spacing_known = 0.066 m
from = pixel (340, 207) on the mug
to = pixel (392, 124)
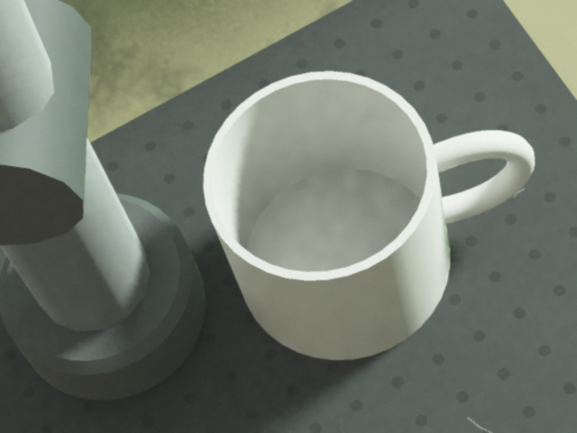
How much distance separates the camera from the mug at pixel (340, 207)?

The depth is 0.828 m.

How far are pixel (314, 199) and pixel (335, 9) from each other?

0.106 m

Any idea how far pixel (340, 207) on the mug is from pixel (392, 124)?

I'll go with the given 0.066 m.

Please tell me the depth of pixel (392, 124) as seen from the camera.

The camera is 0.776 m from pixel (392, 124).

